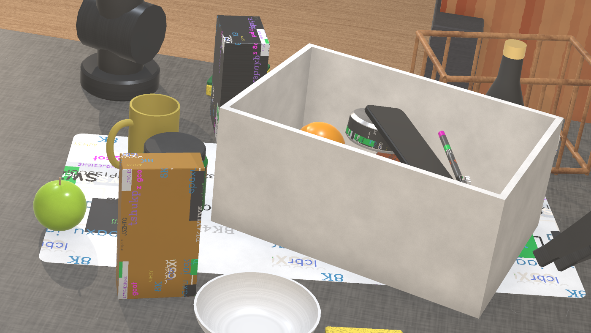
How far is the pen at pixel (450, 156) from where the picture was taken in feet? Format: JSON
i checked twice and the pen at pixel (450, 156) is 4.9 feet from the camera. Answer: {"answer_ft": 4.9}
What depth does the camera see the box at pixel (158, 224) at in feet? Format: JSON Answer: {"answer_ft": 4.4}
